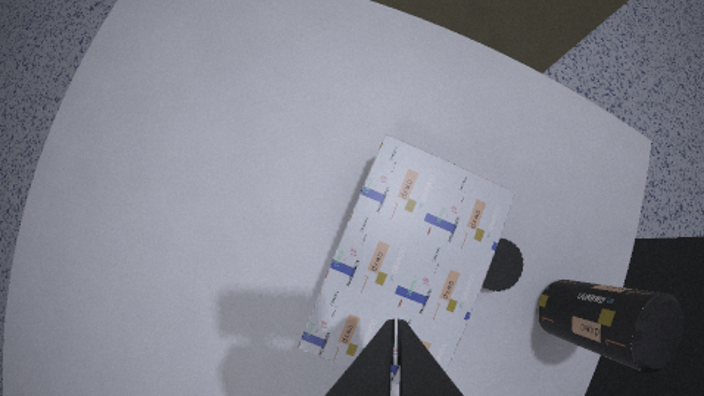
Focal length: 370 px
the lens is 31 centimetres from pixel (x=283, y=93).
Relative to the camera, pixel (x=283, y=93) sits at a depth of 31 centimetres.
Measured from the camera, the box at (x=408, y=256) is 23.3 centimetres away.
